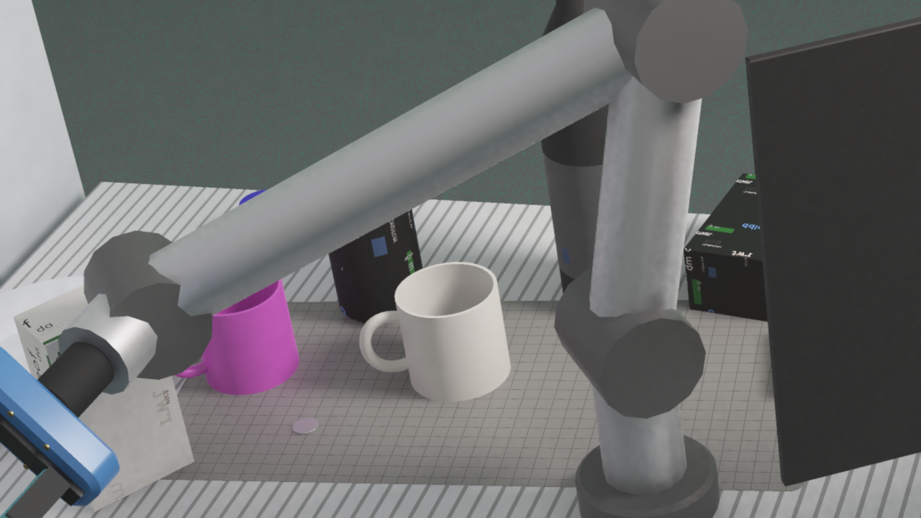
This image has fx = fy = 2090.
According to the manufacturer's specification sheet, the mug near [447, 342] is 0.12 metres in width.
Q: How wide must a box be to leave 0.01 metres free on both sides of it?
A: It works out to 0.14 metres.
